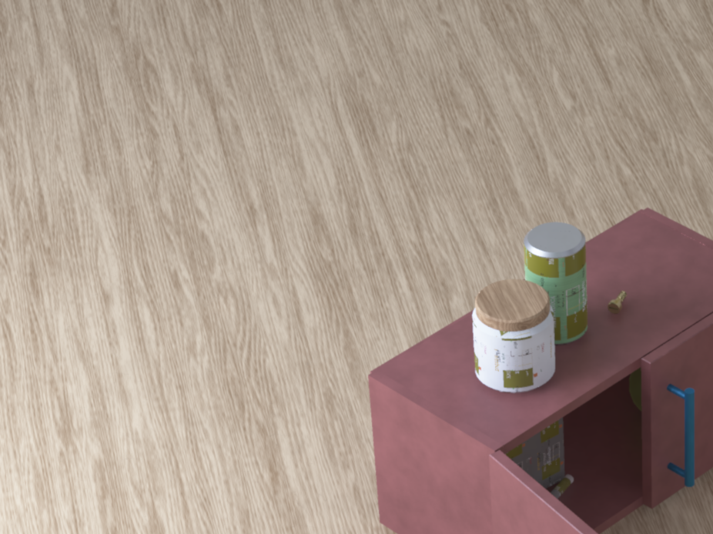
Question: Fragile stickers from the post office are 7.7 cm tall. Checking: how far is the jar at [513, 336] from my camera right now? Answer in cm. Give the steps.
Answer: Real size ≈ 12.0 cm
Edges: (512, 279), (515, 392)
Apparent size = √((515 - 512)² + (392 - 279)²) = 113 px
Focal length ≈ 2940 px
Depth = focal length · real size / apparent size = 2940 · 12.0 / 113 = 312.2 cm
